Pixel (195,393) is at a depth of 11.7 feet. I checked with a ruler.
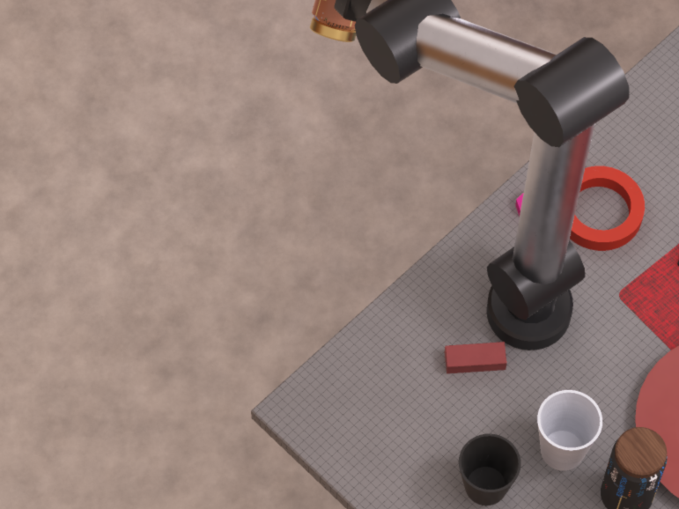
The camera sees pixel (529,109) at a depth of 7.2 feet.
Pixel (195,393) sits 11.7 feet from the camera.
